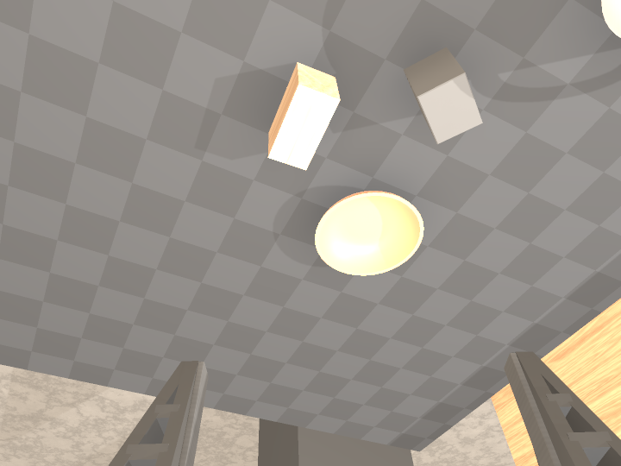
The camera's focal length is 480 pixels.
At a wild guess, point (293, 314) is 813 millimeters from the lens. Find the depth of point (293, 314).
482 millimeters
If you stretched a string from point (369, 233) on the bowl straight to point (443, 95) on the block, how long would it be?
149 millimeters
